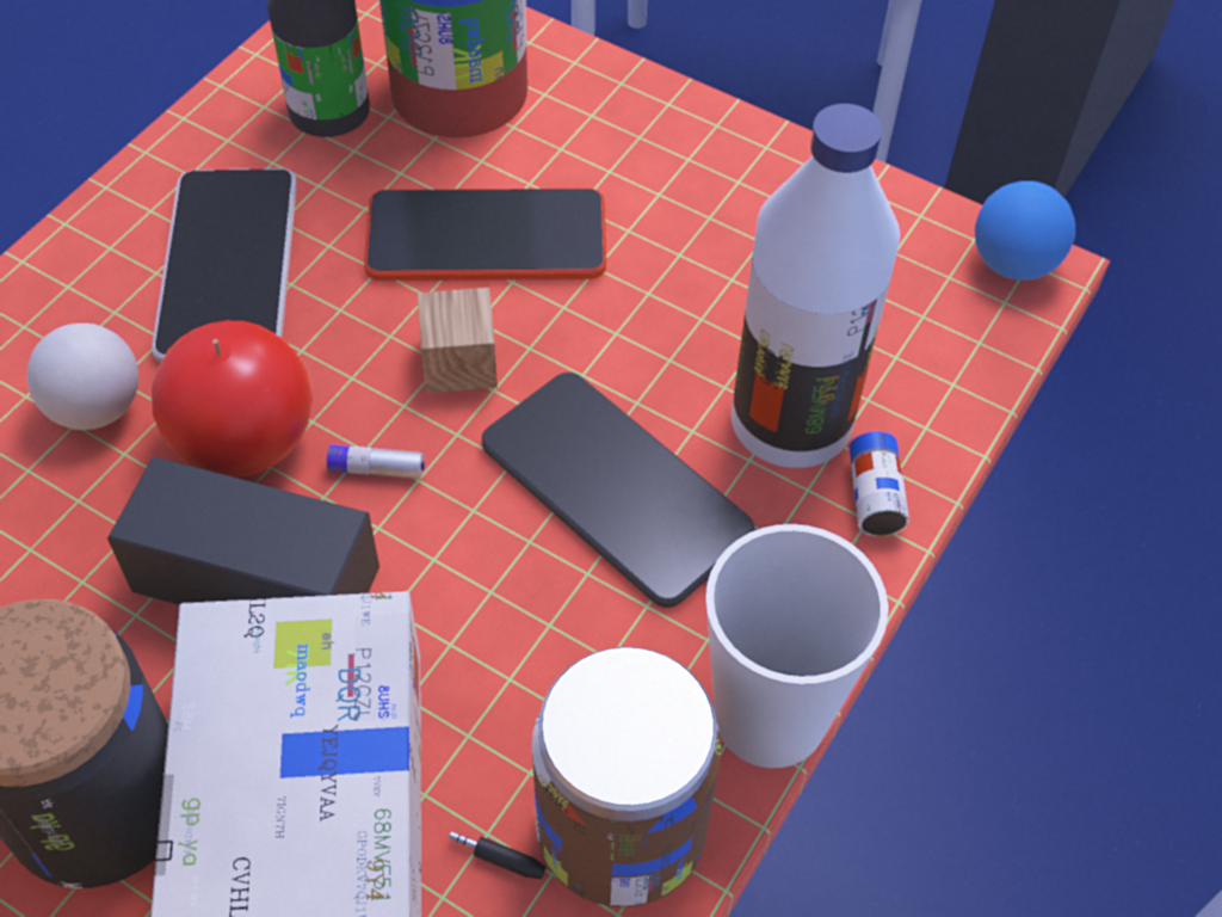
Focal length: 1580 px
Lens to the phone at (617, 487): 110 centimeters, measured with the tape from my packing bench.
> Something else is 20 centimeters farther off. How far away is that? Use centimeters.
130 centimeters.
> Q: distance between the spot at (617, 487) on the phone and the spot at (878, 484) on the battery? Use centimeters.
18 centimeters.
